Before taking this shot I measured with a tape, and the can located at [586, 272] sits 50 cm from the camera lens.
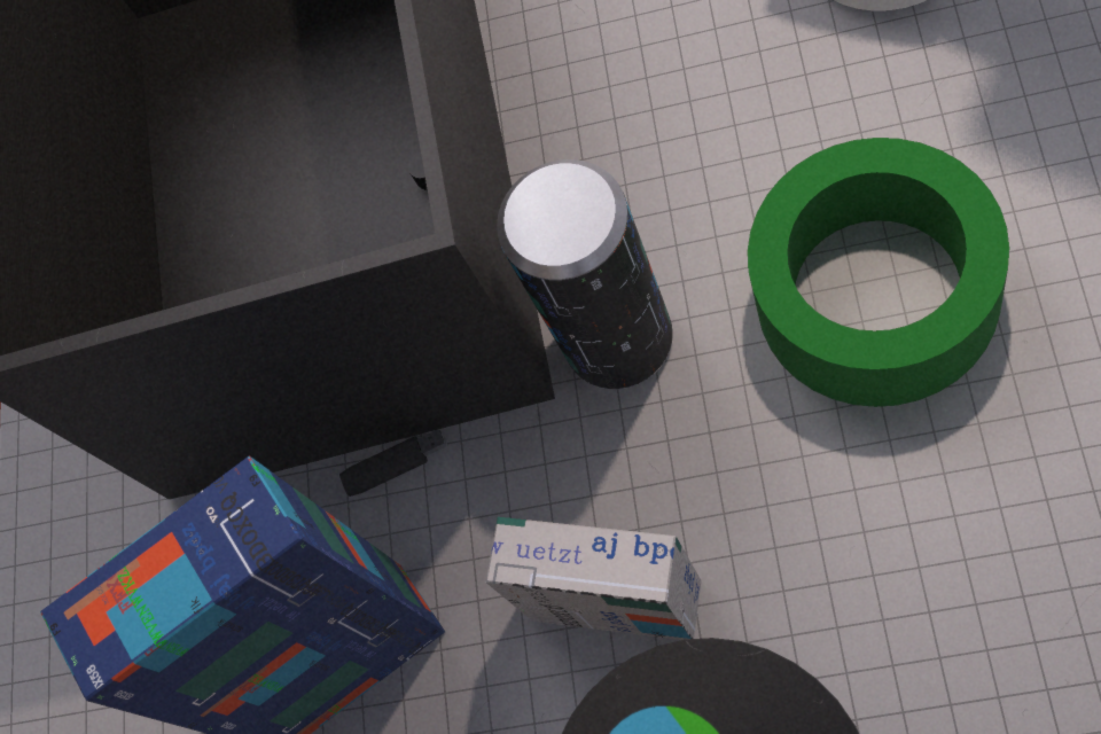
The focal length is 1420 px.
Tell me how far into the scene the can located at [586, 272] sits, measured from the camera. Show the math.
Distance from the camera = 50.0 cm (as stated)
Answer: 50.0 cm
